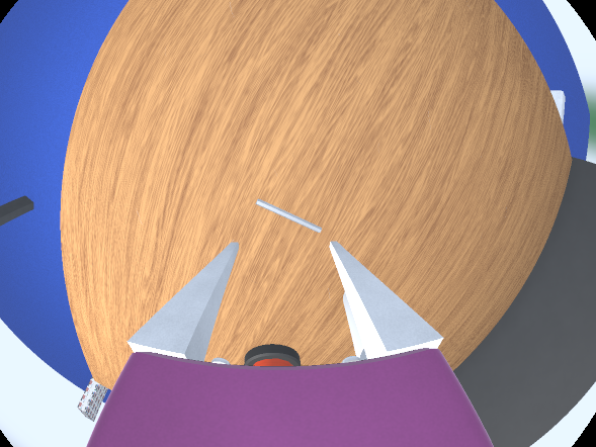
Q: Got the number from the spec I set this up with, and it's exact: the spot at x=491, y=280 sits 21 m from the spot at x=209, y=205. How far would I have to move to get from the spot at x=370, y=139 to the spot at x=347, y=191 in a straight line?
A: 2.4 inches
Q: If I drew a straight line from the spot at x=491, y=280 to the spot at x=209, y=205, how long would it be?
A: I think there's been a mix-up: it looks like 20.8 inches, not 21 m.
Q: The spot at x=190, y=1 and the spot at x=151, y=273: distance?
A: 12.9 inches
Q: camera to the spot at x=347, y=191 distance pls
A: 9 inches
